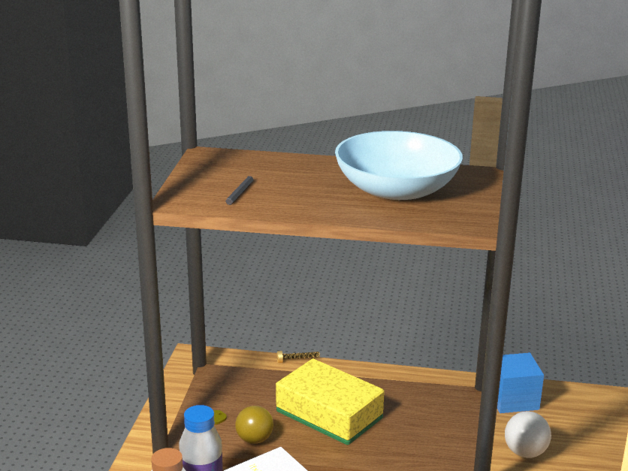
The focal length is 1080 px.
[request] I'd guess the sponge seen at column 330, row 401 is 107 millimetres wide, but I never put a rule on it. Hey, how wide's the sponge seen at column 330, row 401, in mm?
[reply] 78
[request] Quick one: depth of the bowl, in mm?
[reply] 1173
